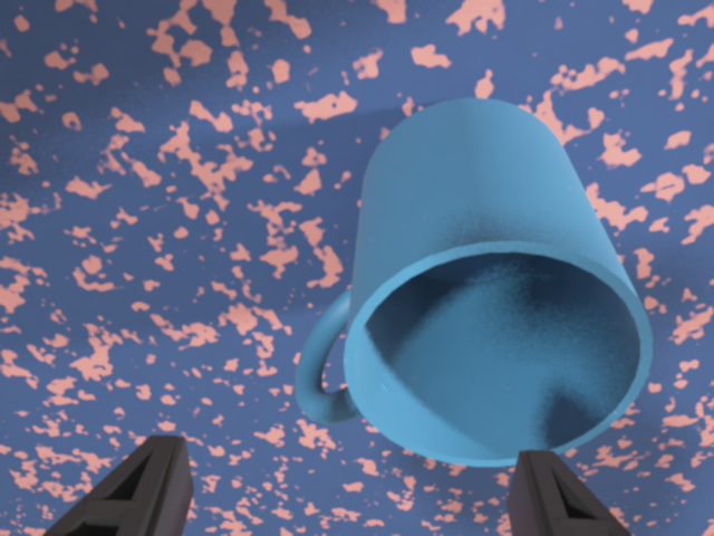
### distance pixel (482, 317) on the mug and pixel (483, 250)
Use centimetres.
9.9 cm

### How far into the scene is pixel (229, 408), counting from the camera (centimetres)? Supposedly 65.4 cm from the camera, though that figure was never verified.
32 cm

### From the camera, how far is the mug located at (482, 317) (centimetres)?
24.3 cm

